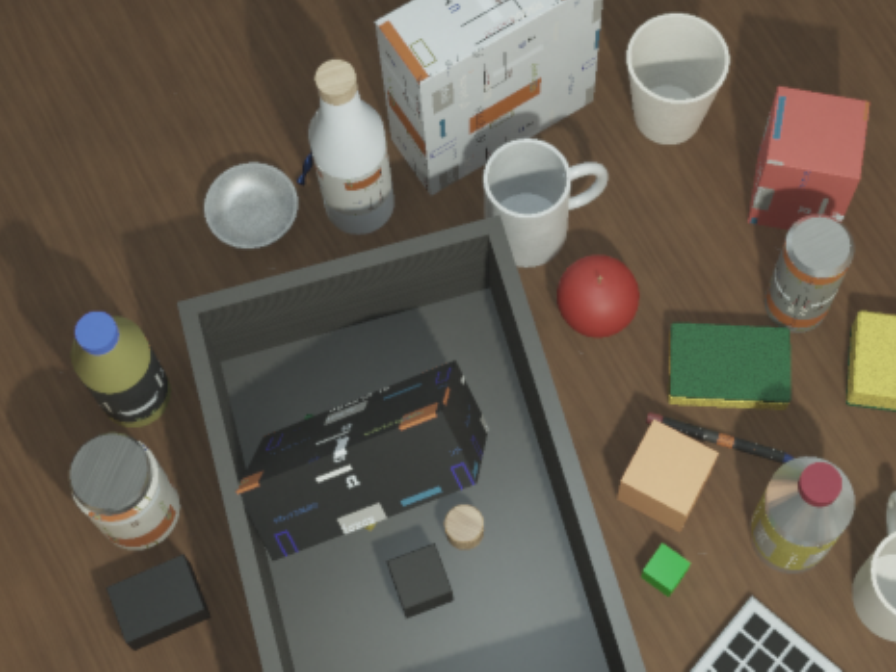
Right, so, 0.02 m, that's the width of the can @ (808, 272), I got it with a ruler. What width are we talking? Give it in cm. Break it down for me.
Real size = 2.0 cm (as stated)
Answer: 2.0 cm
